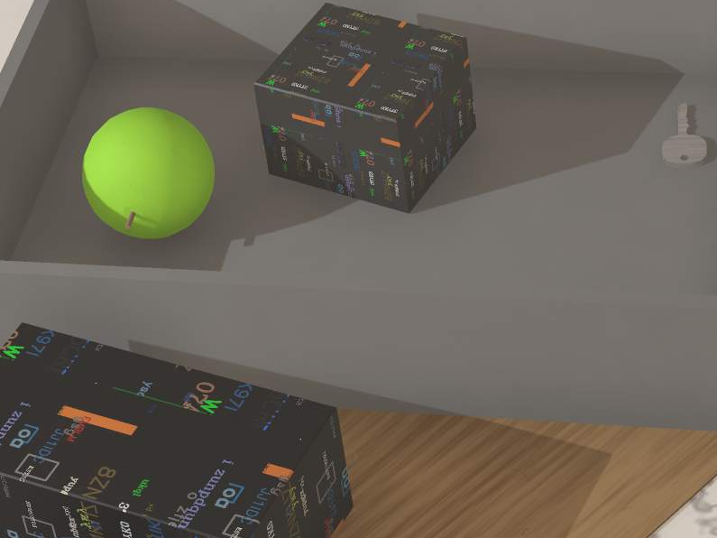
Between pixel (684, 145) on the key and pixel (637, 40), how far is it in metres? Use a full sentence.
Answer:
As the crow flies, pixel (684, 145) on the key to pixel (637, 40) is 0.071 metres.
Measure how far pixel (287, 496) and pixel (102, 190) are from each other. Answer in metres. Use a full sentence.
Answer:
Measured in 3D, the distance from pixel (287, 496) to pixel (102, 190) is 0.243 metres.
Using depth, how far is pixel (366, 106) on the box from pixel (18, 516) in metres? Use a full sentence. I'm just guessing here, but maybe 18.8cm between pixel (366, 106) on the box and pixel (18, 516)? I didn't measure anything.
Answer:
Taking depth into account, pixel (366, 106) on the box and pixel (18, 516) are 0.279 metres apart.
